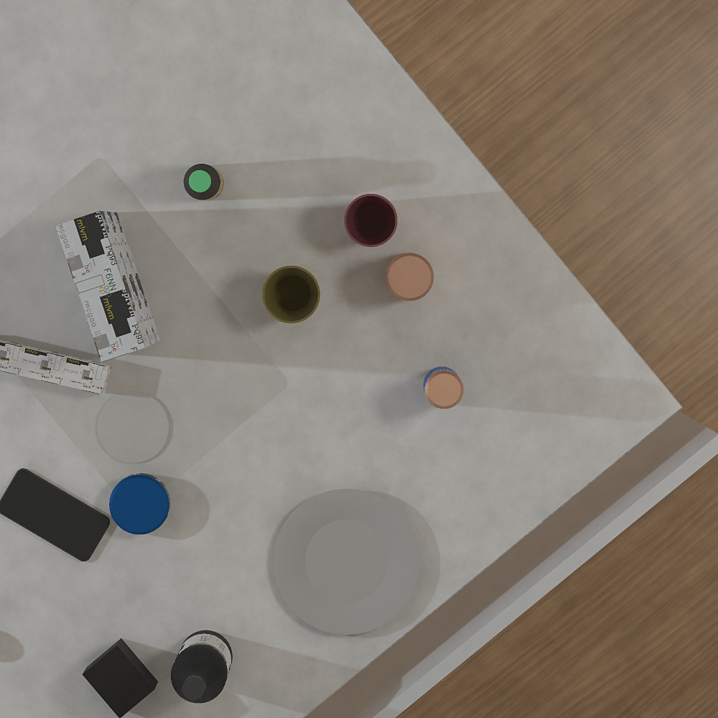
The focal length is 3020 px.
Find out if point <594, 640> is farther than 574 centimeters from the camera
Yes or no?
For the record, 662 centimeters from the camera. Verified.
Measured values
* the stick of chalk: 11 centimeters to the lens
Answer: Yes.
